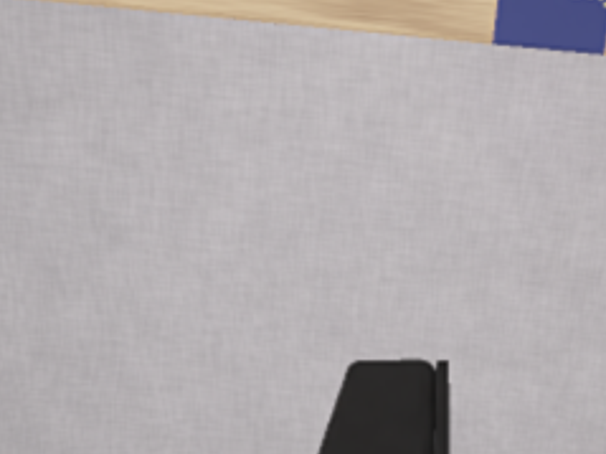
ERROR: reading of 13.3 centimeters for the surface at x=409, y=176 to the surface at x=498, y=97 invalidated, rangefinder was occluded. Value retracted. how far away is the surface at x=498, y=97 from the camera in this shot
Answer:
113 centimeters.
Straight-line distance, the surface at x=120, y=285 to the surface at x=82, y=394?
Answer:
16 centimeters.
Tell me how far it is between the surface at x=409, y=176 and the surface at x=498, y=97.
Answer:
12.8 centimeters.
